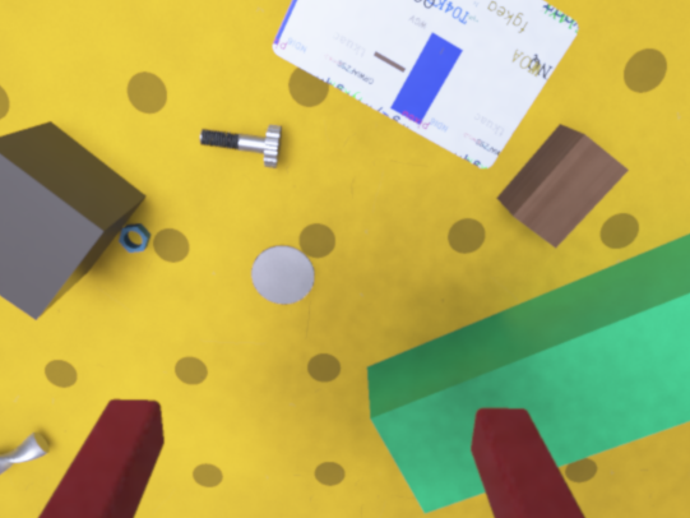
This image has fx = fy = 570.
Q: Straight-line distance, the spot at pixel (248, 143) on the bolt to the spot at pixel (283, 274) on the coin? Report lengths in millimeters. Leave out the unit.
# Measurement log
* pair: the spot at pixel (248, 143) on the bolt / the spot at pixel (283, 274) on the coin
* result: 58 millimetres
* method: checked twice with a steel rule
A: 58
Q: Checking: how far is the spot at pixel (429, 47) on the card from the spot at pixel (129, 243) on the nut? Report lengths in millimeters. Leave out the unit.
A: 141
